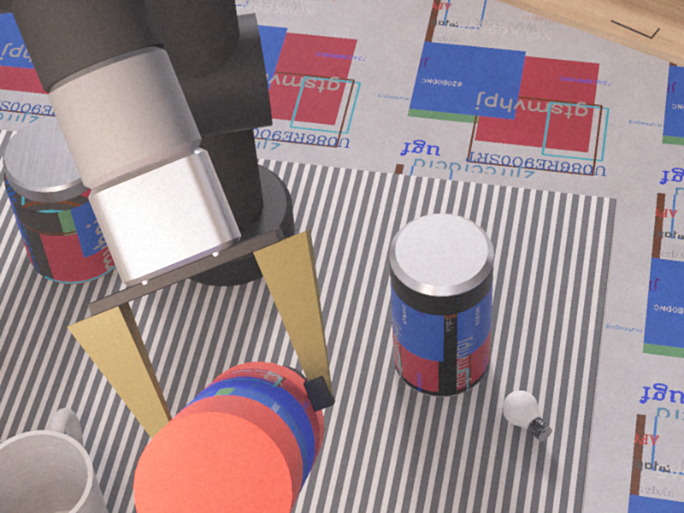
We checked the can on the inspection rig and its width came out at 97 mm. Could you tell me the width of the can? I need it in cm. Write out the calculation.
Real size = 9.7 cm (your figure)
Answer: 9.7 cm
